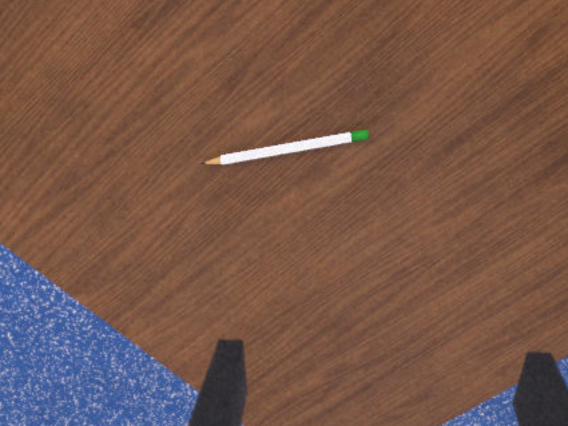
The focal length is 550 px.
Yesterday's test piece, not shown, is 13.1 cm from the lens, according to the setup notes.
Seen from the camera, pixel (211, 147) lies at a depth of 42.5 cm.
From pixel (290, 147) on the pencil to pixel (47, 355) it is 151.8 cm.
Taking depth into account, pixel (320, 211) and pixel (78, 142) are 19.2 cm apart.
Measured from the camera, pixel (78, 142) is 43.4 cm away.
